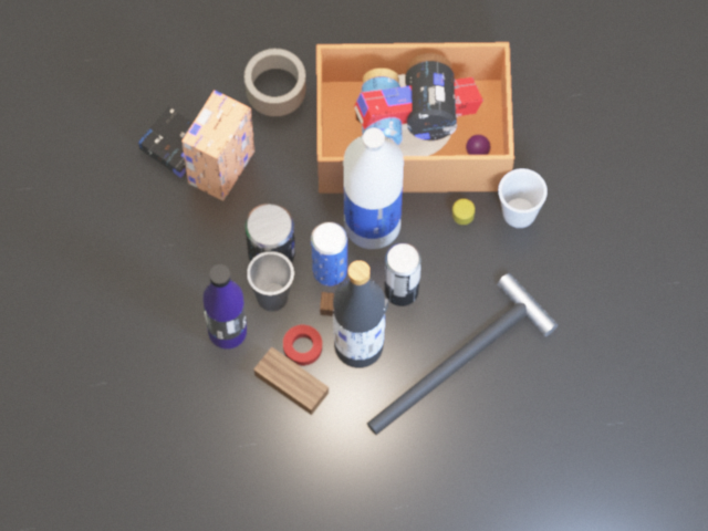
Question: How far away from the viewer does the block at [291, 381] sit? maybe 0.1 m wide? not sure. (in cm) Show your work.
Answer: Actual span ≈ 4.9 cm
Edge pixels: (282, 394), (301, 367)
Apparent span = √((301 - 282)² + (394 - 367)²) = 33 px
Focal length ≈ 2420 px
Distance = focal length · actual span / apparent span = 2420 · 4.9 / 33 = 359.3 cm
